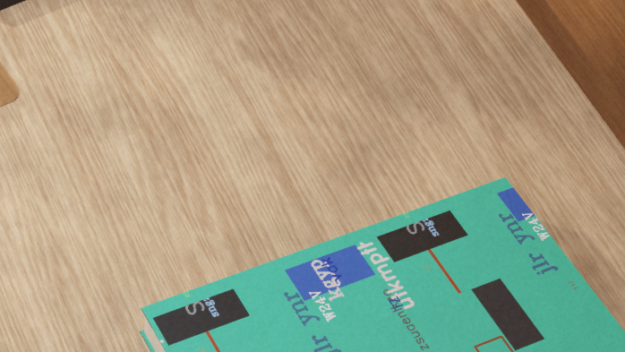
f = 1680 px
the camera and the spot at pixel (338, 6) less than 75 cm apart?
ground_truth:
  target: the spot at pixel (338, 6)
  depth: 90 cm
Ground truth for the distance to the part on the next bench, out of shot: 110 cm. no
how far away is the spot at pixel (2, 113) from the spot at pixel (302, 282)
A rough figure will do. 18 cm
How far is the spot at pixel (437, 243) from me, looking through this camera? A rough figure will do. 78 cm
